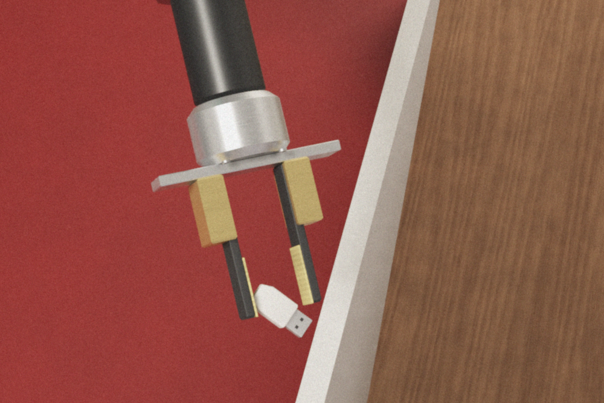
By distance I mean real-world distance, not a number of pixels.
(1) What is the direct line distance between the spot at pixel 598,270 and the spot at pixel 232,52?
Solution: 168.2 centimeters
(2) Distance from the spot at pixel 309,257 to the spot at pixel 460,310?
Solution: 152.9 centimeters
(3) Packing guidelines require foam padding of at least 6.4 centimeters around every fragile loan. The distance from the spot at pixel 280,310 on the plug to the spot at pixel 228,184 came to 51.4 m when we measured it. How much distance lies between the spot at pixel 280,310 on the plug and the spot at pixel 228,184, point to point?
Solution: Roughly 51.4 centimeters. The 51.4 m figure must have the wrong number or unit.
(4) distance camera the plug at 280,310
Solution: 75.6 centimeters
